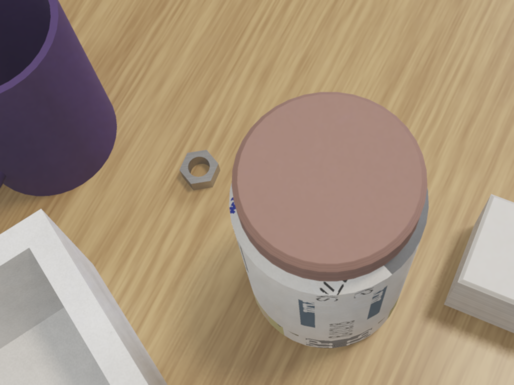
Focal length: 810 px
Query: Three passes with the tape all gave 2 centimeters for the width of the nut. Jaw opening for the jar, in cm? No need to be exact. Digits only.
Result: 7
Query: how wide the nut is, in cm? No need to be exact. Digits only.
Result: 2
